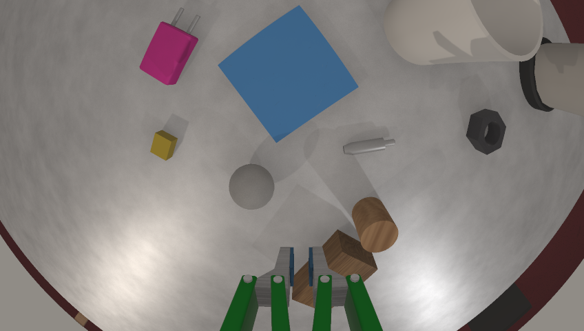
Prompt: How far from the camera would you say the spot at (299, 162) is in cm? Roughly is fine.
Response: about 21 cm

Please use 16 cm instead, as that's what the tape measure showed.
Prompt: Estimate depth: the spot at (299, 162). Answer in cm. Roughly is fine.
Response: 16 cm

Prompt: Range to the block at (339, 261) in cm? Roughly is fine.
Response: about 15 cm

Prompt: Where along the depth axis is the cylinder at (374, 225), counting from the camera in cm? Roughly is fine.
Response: about 14 cm

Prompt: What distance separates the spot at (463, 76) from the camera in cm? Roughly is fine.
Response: about 13 cm

